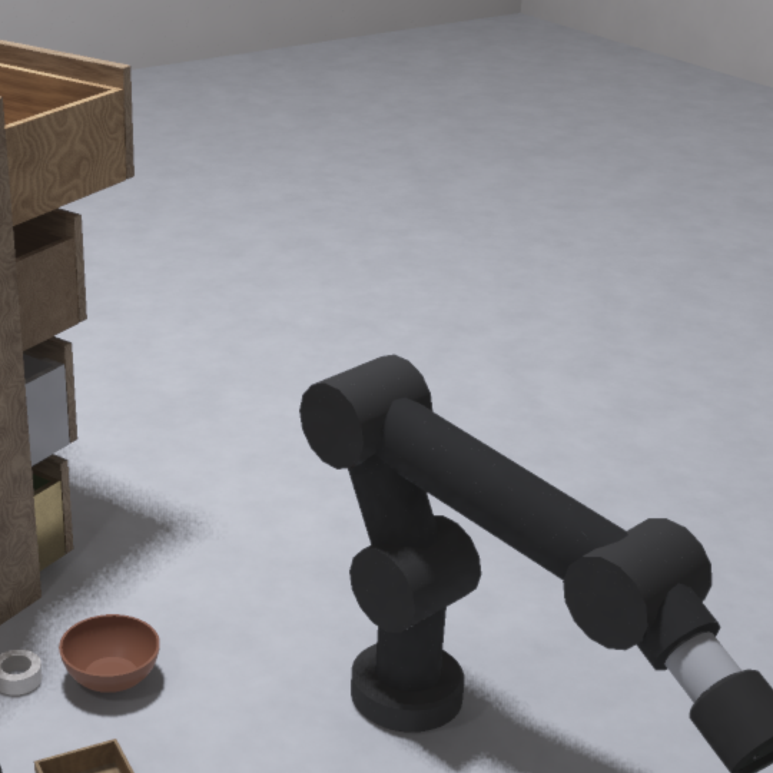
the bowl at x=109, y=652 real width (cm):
10
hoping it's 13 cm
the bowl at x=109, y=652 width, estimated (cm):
10
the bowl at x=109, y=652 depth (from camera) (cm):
152
